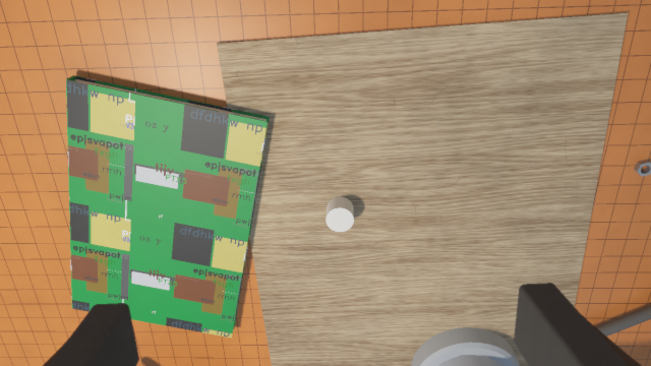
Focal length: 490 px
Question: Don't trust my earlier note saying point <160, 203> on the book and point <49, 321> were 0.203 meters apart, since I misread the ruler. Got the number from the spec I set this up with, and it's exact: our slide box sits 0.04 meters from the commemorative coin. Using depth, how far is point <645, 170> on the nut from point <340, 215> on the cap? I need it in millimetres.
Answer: about 215 mm

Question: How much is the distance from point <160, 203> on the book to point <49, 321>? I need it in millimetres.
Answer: about 175 mm

